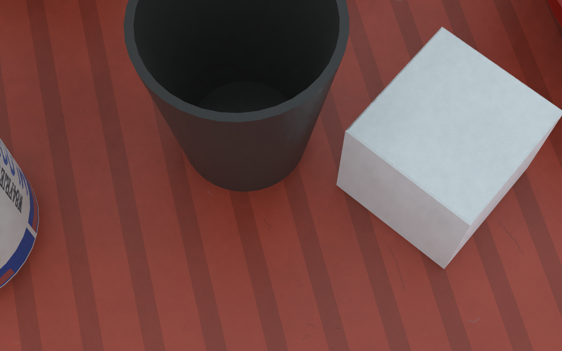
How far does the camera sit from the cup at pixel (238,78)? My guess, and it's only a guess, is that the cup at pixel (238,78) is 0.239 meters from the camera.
approx. 0.349 meters
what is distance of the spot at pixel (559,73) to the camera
approx. 0.358 meters
